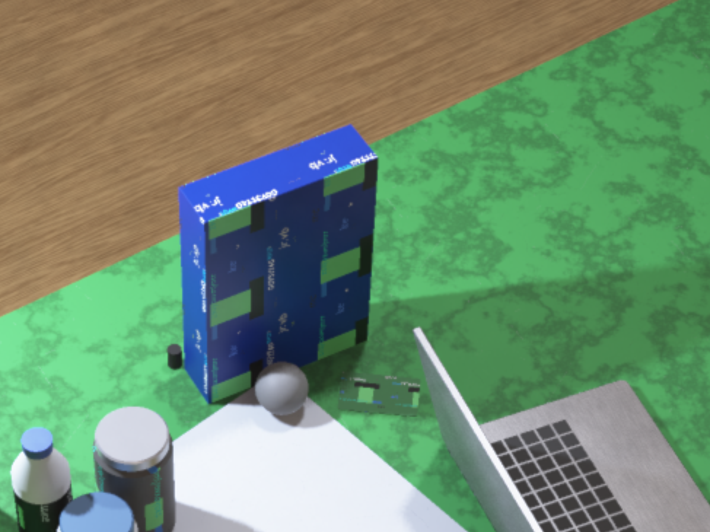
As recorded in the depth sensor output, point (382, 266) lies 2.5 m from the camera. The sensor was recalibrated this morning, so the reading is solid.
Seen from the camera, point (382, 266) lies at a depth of 2.5 m.
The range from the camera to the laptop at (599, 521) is 2.25 m.
